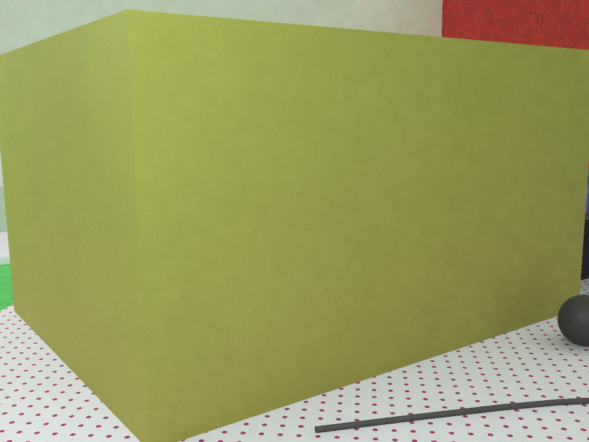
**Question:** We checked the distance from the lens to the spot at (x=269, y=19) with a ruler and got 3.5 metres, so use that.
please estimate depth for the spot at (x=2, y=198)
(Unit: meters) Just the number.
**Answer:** 2.928

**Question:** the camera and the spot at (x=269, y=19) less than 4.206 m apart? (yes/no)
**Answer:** yes

